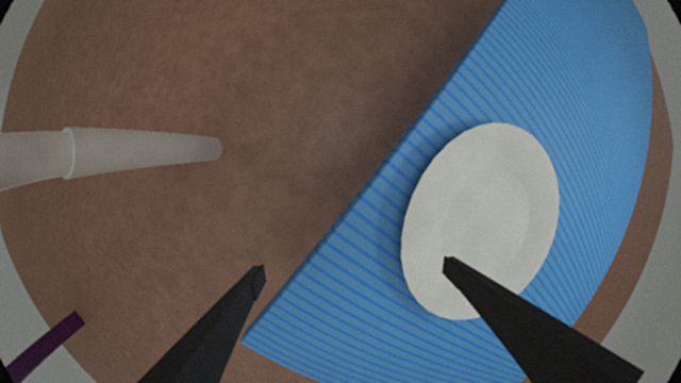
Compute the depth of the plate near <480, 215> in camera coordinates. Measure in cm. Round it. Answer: 25 centimeters.
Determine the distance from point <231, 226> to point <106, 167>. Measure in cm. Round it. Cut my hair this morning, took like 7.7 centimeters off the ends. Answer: 60 centimeters.
